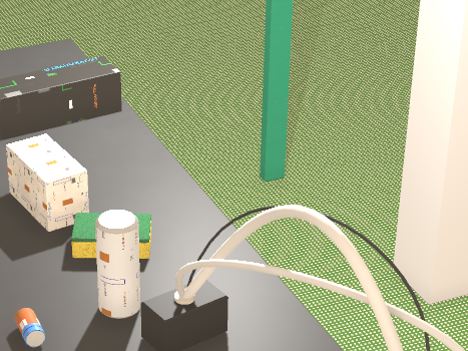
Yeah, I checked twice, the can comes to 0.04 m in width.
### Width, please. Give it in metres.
0.04

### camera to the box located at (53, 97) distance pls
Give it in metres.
1.66

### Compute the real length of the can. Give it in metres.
0.11

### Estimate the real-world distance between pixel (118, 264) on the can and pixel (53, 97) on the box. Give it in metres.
0.42

